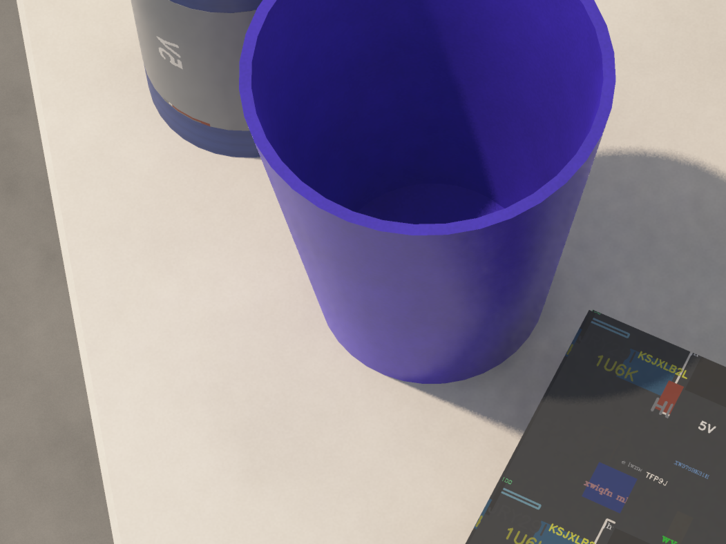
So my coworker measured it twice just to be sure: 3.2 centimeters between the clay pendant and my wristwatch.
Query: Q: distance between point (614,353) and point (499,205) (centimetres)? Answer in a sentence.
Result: It comes to 7.4 centimetres.
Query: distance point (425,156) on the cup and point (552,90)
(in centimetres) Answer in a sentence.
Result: They're about 6.2 centimetres apart.
